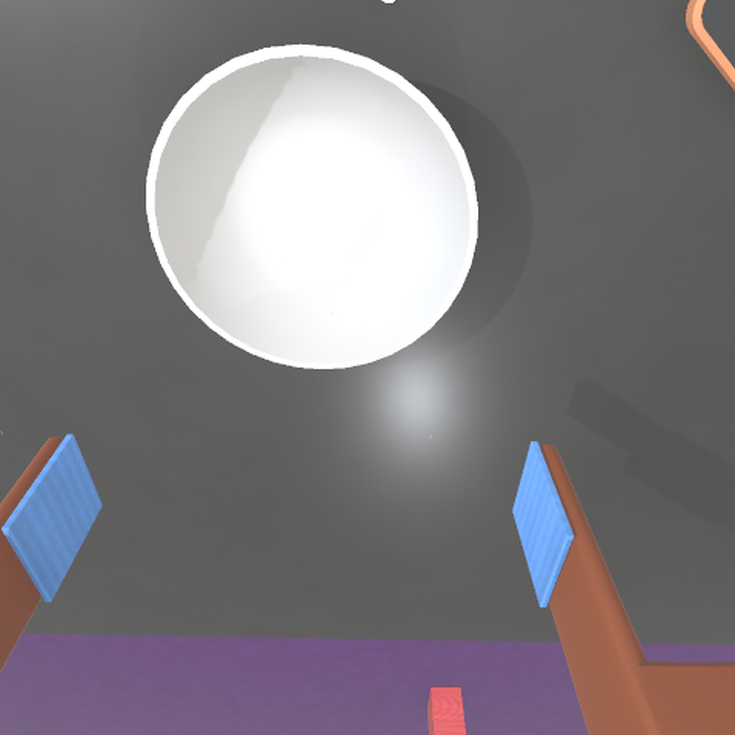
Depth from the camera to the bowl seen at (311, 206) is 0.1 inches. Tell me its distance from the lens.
Roughly 8.8 inches. The 0.1 inches figure must have the wrong number or unit.

